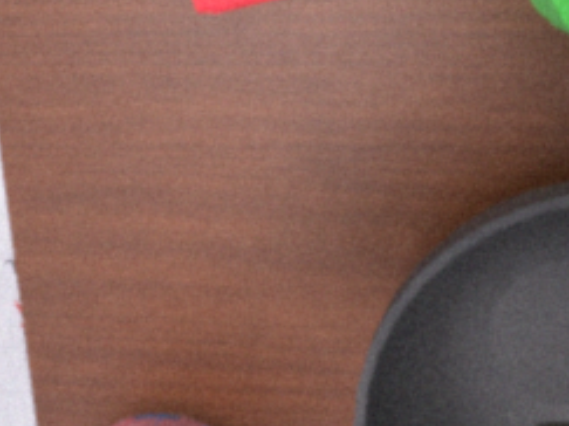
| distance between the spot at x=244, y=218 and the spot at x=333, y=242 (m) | 0.034 |
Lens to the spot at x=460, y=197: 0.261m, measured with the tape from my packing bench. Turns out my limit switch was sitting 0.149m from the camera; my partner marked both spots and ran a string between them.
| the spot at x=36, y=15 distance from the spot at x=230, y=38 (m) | 0.073 |
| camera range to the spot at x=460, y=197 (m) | 0.261 |
